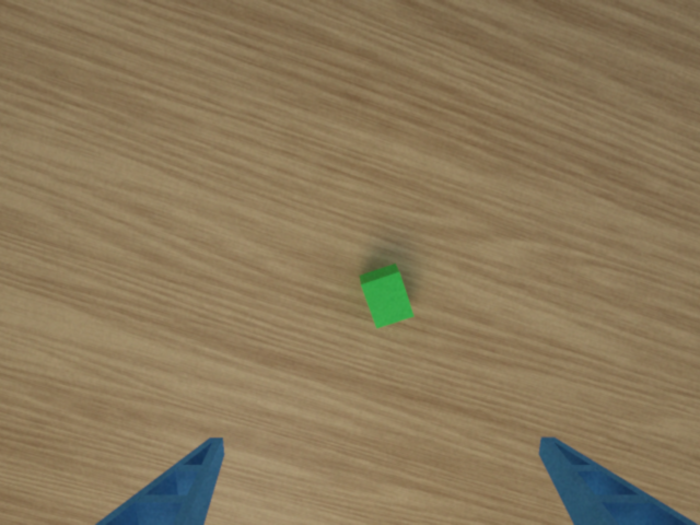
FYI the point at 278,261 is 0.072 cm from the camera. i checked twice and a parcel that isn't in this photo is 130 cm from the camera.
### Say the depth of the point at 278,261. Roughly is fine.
I think there's been a mix-up: it looks like 21 cm, not 0.072 cm.

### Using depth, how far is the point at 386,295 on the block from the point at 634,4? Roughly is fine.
It comes to 15 cm.

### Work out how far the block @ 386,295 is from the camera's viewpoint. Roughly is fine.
Somewhere near 20 cm.

